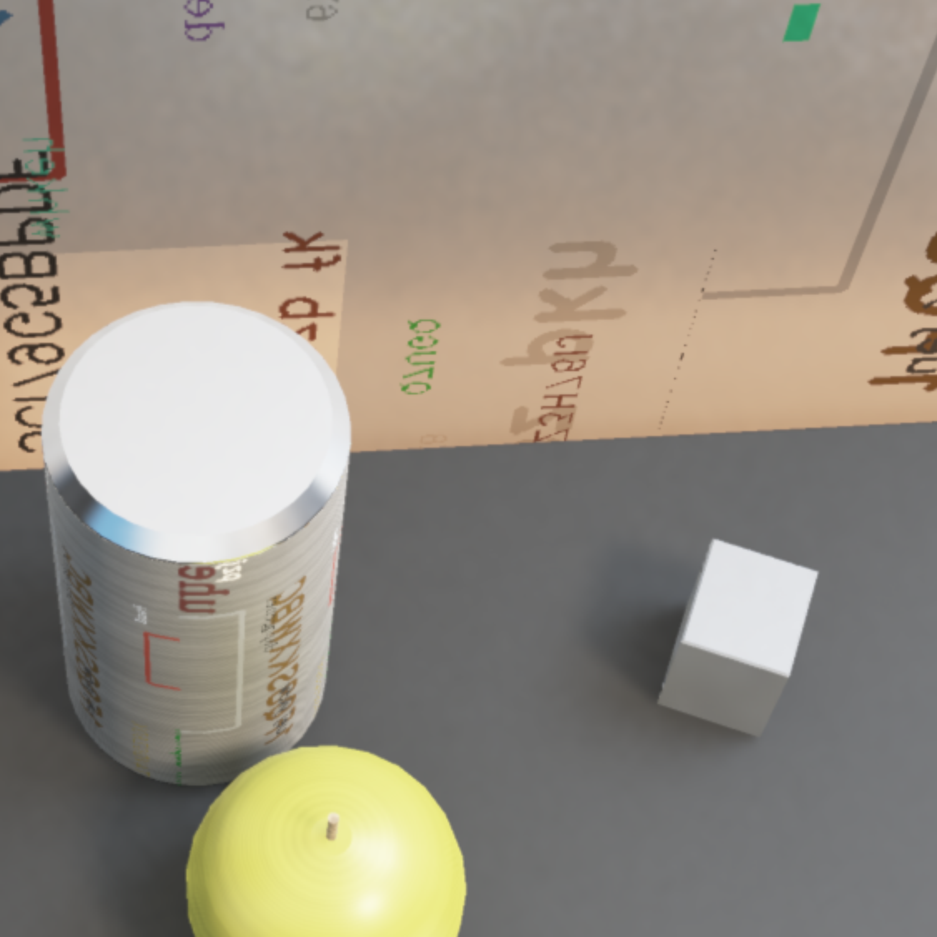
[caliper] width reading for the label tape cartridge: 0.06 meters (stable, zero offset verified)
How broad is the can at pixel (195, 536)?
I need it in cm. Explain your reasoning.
Depth ≈ 51.1 cm
Endpoints: (54, 544), (338, 544)
Size in the image = 338 − 54 = 284 px
Focal length ≈ 2340 px
Physical size = depth × size in the image / focal length = 51.1 × 284 / 2340 = 6.2 cm
